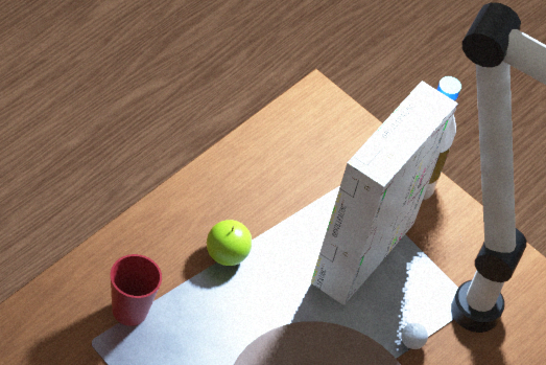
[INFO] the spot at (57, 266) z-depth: 2.73 m.
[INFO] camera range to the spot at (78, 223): 3.51 m.
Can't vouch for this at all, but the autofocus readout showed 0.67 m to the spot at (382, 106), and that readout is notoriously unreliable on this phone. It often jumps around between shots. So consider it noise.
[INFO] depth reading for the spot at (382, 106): 3.78 m.
